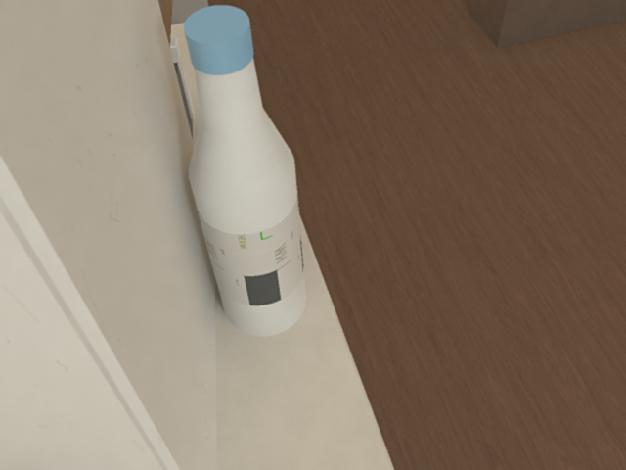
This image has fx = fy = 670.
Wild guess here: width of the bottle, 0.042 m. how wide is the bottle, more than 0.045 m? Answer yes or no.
Yes.
